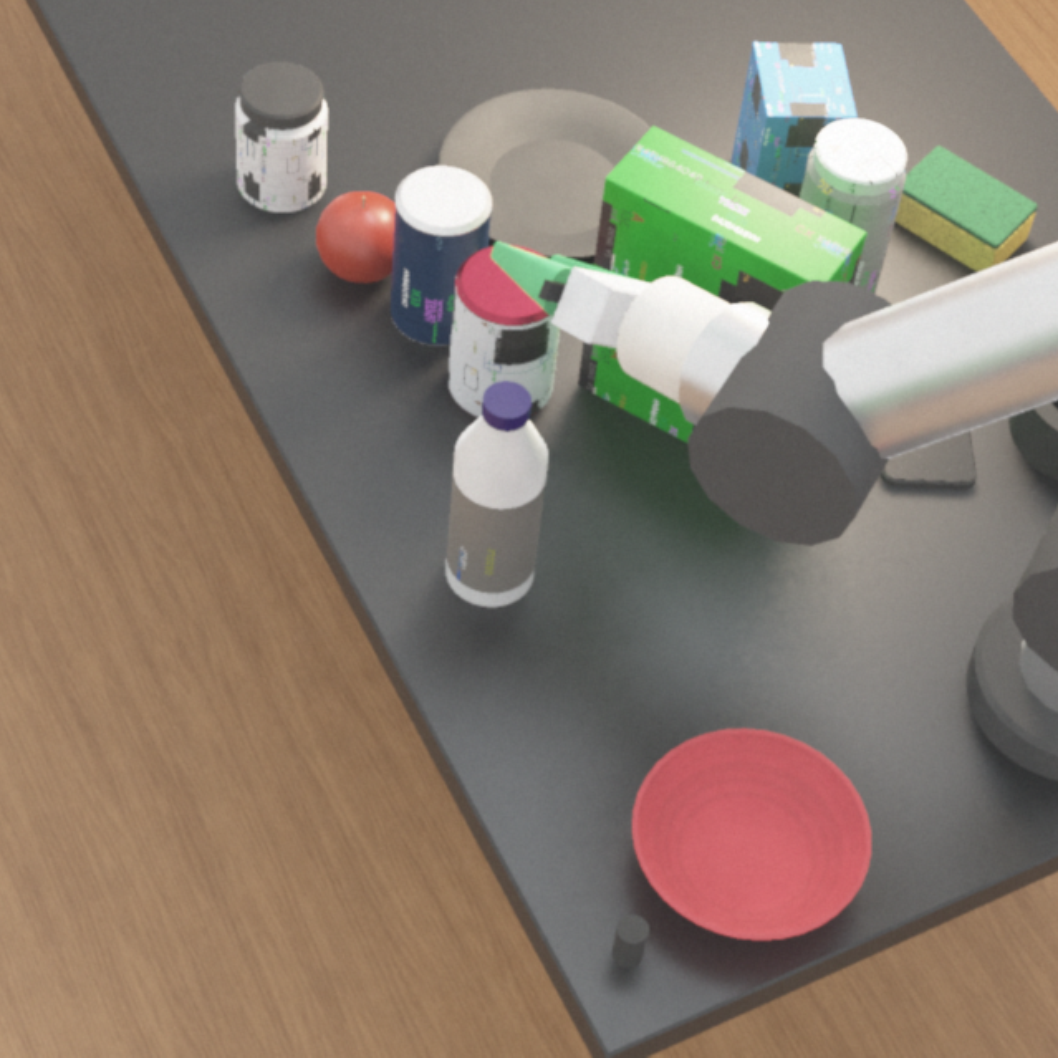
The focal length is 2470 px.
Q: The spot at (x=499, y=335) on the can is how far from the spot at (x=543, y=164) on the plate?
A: About 0.28m.
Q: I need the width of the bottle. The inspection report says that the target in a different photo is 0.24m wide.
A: About 0.06m.
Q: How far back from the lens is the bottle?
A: About 1.55m.
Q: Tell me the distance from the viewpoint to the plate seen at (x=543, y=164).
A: About 1.89m.
